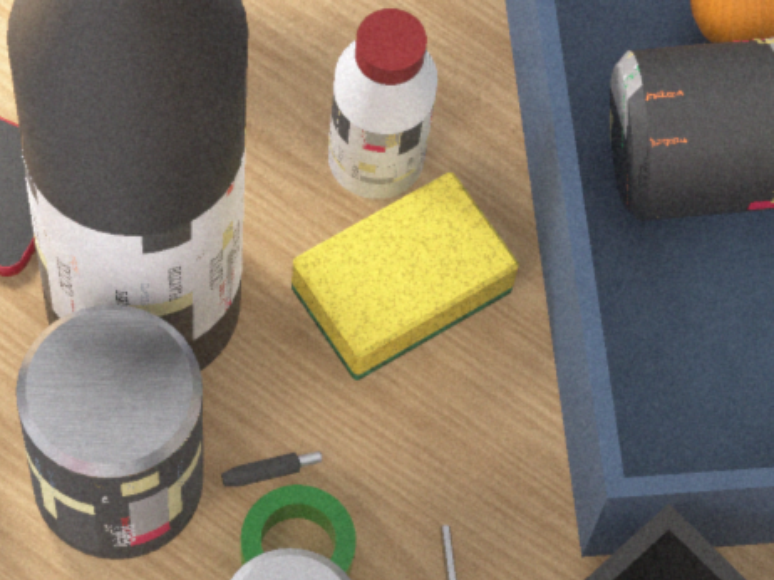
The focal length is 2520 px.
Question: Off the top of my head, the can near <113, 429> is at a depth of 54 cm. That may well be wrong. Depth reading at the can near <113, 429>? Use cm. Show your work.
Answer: Actual size: about 7.1 cm
Opposite edges: (22, 432), (201, 432)
Size in the image = 201 - 22 = 179 px
Distance = focal length * actual size / size in the image = 2520 * 7.1 / 179 = 100.0 cm
